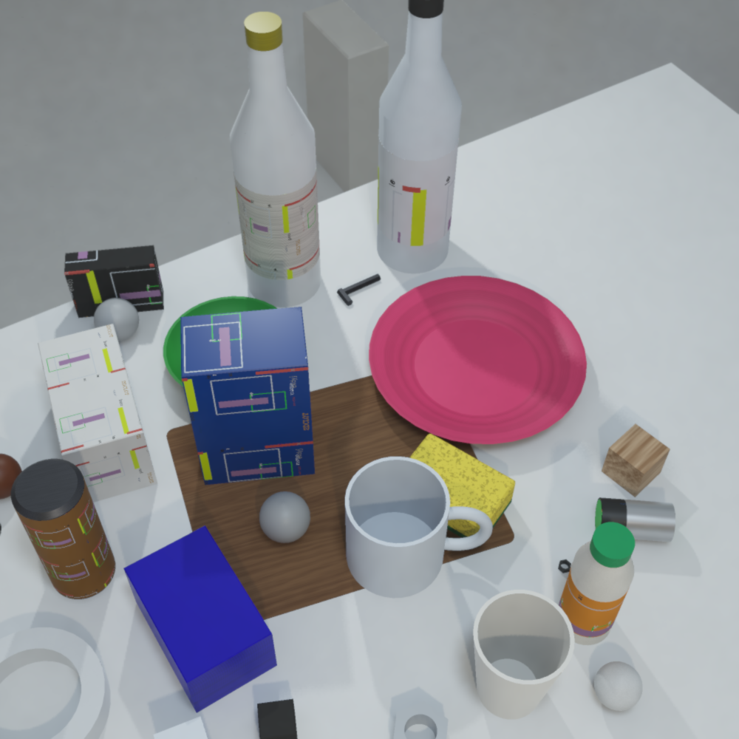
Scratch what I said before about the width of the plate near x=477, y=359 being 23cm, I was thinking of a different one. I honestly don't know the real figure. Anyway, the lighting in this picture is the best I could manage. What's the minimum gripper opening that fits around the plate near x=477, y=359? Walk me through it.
Depth ~ 98.4 cm
Edges: (369, 359), (585, 359)
Apparent size = 585 - 369 = 216 px
Focal length ~ 1040 px
Physical size = depth * apparent size / focal length = 98.4 * 216 / 1040 = 20.4 cm
